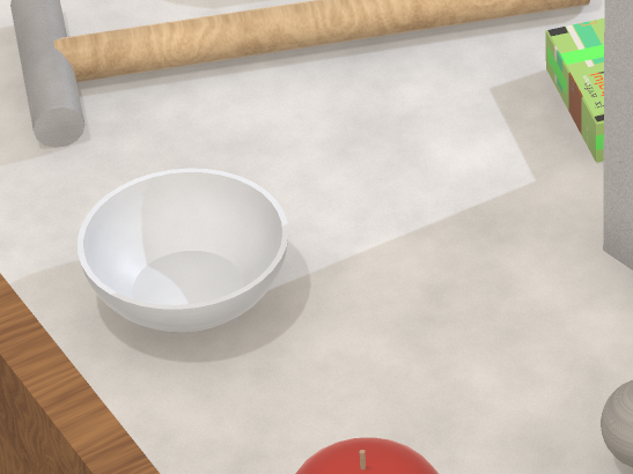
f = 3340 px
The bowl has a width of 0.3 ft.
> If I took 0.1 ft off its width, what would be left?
0.2 ft
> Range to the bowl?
4.9 ft
